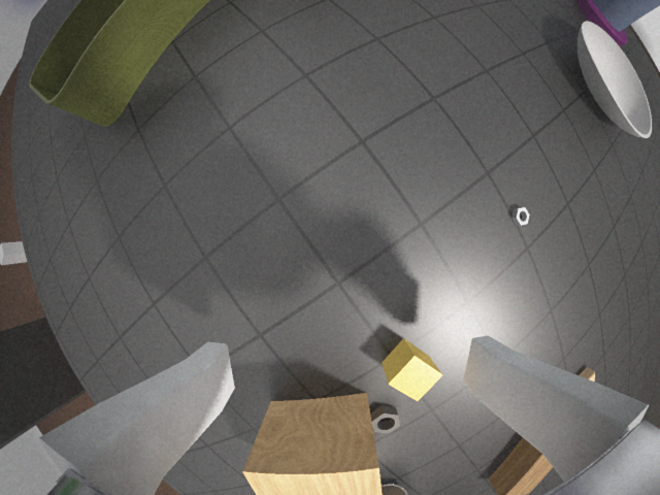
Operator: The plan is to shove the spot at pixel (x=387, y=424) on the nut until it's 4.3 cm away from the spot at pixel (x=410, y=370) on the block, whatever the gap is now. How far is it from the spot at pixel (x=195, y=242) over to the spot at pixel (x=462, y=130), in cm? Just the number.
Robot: 16.4
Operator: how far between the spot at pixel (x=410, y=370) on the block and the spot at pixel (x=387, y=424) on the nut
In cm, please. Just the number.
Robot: 5.5
